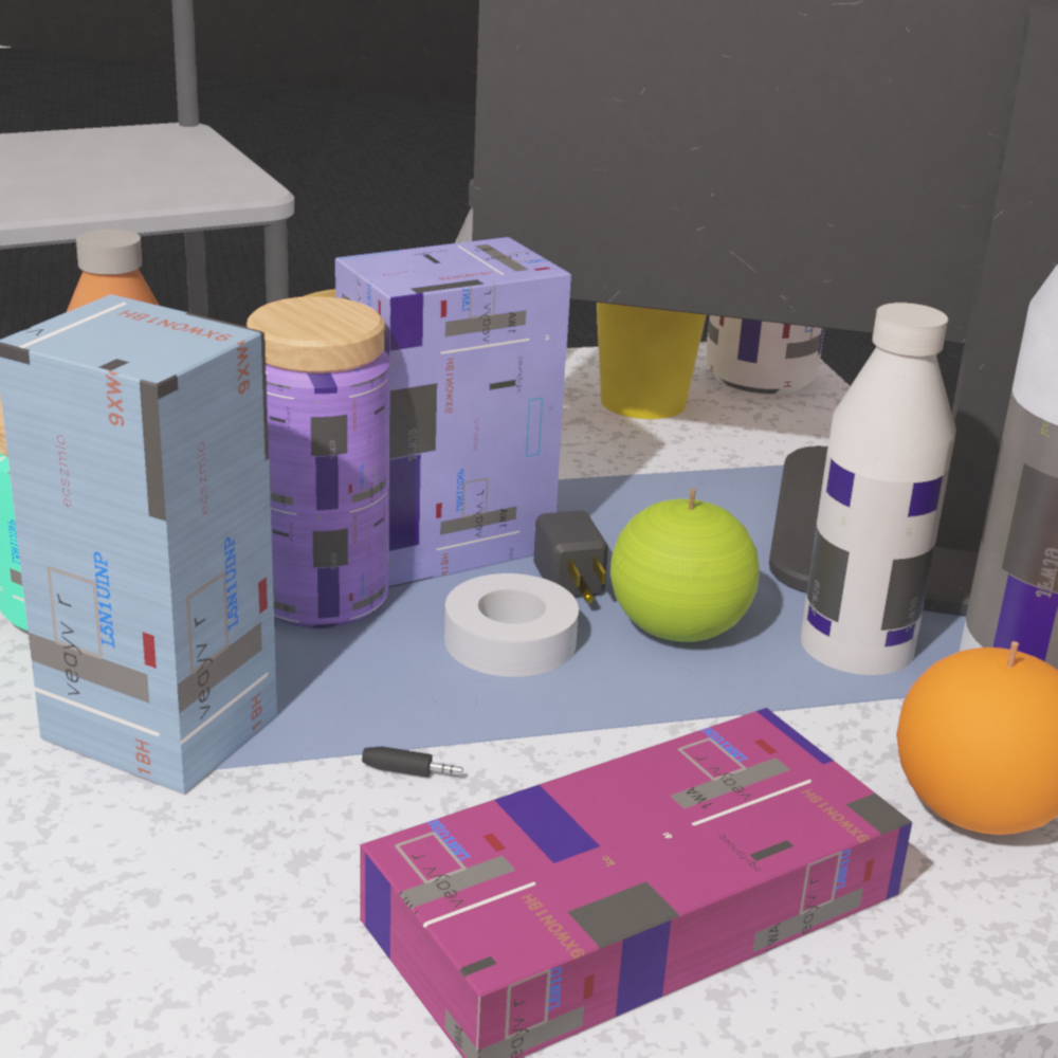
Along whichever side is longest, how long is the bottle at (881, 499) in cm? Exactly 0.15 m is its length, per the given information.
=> 15 cm
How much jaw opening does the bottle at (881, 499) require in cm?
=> roughly 4.6 cm
